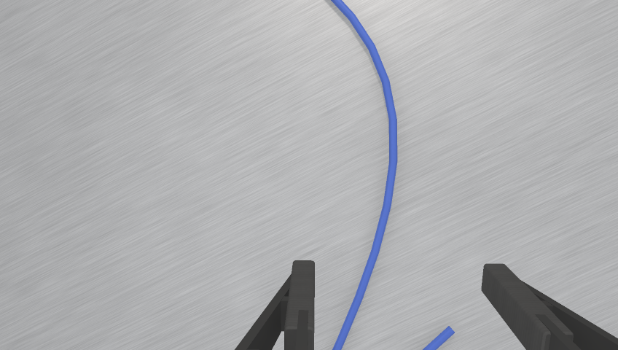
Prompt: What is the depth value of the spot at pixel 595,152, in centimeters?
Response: 19.7 cm

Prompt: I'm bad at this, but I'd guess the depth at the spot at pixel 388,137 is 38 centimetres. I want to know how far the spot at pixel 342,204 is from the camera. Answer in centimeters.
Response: 21 cm

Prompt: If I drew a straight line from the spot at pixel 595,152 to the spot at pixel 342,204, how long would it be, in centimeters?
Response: 11.6 cm

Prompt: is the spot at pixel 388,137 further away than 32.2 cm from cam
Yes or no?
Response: no

